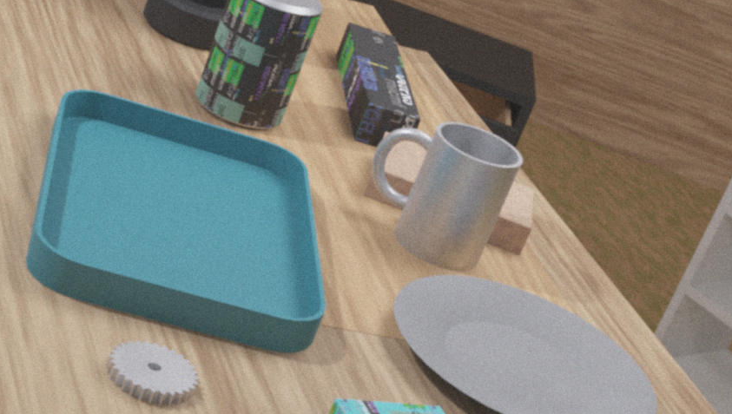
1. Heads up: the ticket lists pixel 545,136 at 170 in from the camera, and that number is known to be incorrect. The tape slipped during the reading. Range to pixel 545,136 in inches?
172.4
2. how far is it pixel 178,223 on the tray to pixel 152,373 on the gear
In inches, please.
8.2
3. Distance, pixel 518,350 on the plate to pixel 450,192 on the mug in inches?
5.2
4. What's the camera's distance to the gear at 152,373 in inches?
37.1
